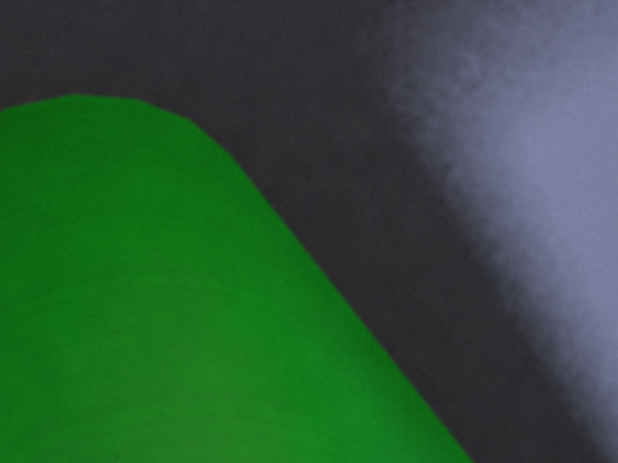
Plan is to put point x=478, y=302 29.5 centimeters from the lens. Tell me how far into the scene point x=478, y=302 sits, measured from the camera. 12.4 centimeters
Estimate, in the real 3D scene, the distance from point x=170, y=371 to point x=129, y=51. 3.6 centimeters
